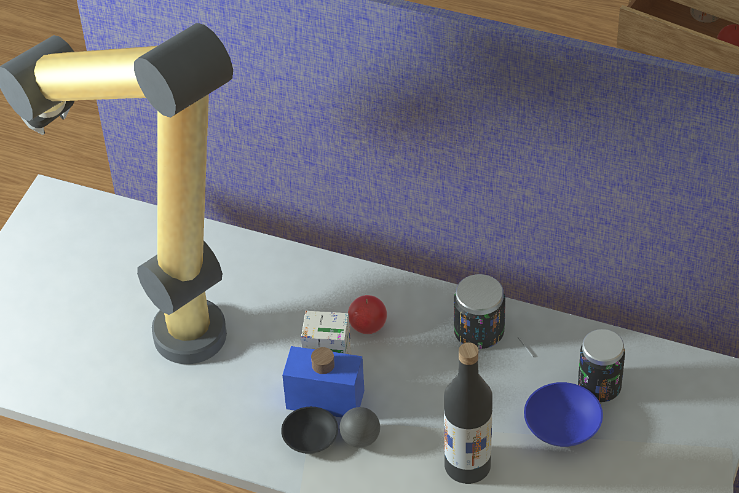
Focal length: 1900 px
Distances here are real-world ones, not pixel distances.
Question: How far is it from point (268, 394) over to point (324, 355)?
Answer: Somewhere around 0.16 metres.

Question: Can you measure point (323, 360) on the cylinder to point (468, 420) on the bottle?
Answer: Roughly 0.29 metres.

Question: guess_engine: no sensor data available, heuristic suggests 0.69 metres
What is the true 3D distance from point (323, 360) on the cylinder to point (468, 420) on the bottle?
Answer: 0.29 metres

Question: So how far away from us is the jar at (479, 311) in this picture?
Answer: About 3.19 metres.

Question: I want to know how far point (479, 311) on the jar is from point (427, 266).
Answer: 0.59 metres

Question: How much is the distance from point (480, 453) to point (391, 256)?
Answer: Close to 0.84 metres.

